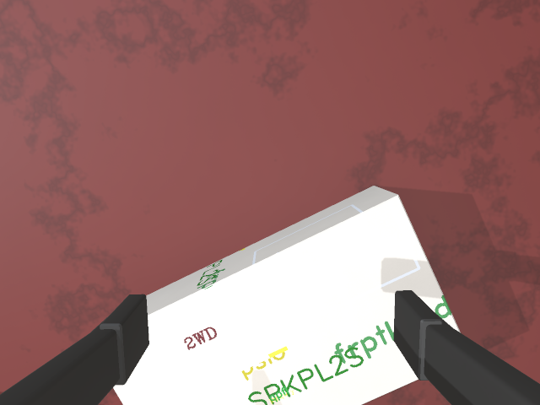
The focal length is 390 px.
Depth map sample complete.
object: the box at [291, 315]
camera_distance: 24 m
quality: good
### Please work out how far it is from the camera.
Roughly 23.7 centimeters. The 24 m figure must have the wrong number or unit.

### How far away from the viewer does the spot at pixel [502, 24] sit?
26.6 centimeters.

